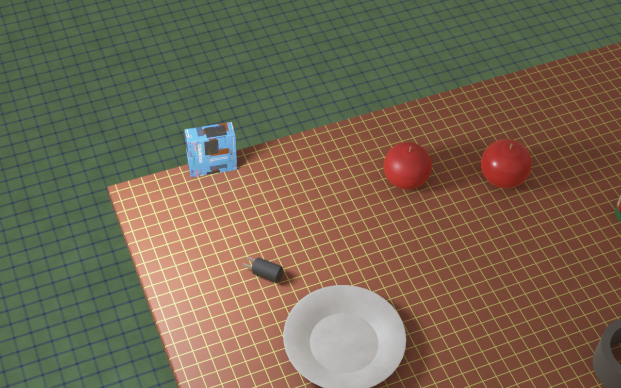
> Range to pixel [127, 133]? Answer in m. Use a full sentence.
The camera is separated from pixel [127, 133] by 2.83 m.
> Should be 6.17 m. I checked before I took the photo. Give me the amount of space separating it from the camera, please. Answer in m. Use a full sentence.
The z-distance from the camera to pixel [127, 133] is 6.17 m.
